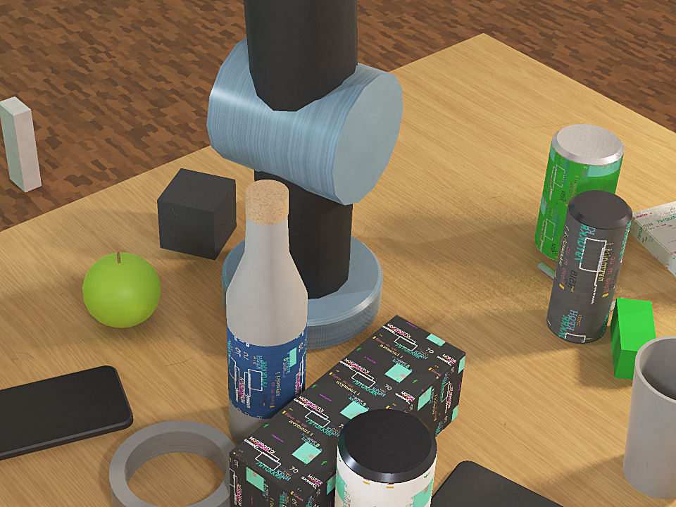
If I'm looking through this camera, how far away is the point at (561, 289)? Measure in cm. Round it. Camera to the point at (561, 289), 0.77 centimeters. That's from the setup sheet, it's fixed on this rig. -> Roughly 103 centimeters. The 0.77 centimeters figure must have the wrong number or unit.
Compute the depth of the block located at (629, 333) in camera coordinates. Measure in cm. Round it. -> Estimated at 102 centimeters.
